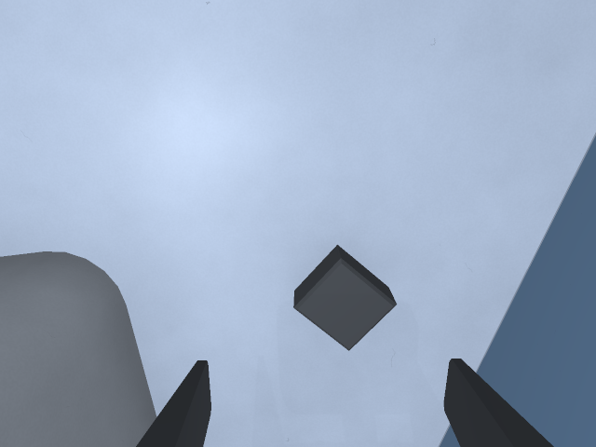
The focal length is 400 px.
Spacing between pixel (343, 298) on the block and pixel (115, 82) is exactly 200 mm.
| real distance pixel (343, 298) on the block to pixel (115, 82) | 200 mm. |
